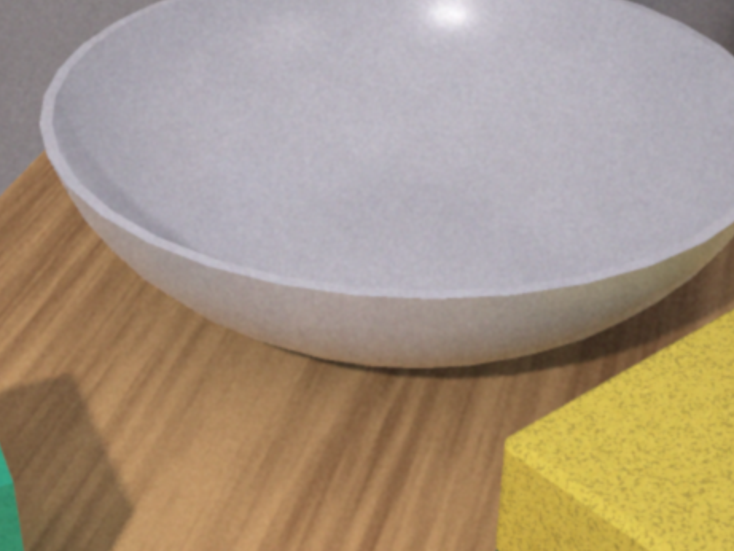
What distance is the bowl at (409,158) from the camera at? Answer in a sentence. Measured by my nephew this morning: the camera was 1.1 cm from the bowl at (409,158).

That 1.1 cm doesn't fit this picture. I'd estimate 44.6 cm.

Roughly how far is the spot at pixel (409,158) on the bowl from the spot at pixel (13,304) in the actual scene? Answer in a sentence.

It's about 13.1 cm.

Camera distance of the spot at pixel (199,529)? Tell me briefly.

Close to 31.4 cm.

